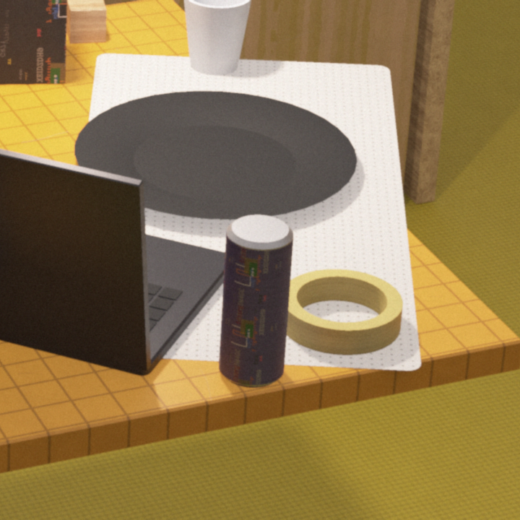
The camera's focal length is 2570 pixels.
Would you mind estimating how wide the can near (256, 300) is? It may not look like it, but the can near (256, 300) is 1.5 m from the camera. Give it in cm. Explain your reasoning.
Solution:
Distance = 150.0 cm (given)
Edge pixels: (223, 299), (288, 303)
Size in the image = √((288 − 223)² + (303 − 299)²) = 65 px
Physical size = distance × size in the image ÷ focal length = 150.0 × 65 ÷ 2570 = 3.8 cm
